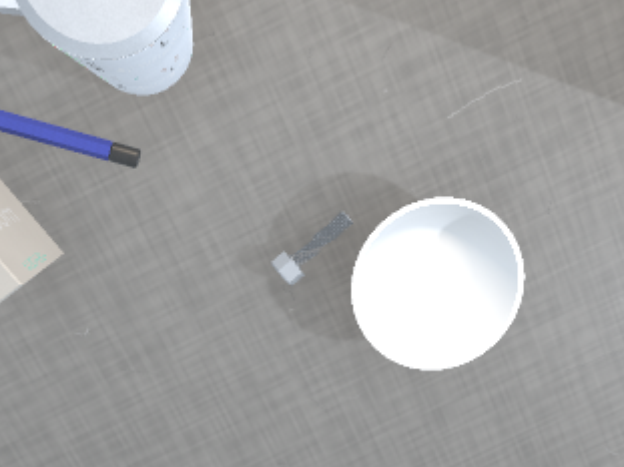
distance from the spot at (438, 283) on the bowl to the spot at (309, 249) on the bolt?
0.079 meters
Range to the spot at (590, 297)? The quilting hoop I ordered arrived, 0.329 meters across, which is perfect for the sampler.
0.368 meters
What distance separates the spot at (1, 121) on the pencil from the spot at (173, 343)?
0.149 meters
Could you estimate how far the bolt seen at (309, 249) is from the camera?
0.319 meters
